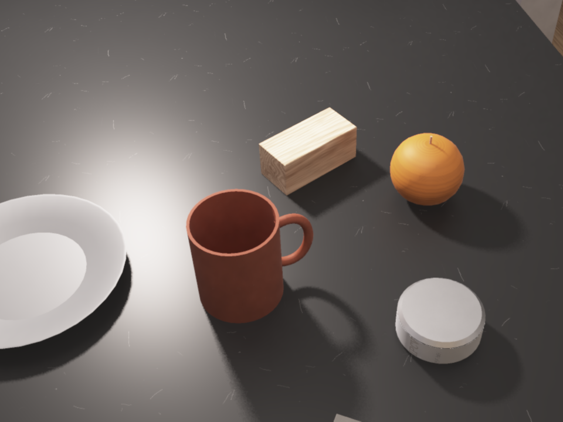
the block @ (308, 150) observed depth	871 millimetres.
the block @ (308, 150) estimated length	124 millimetres.
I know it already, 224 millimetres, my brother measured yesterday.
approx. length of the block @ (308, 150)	224 millimetres.
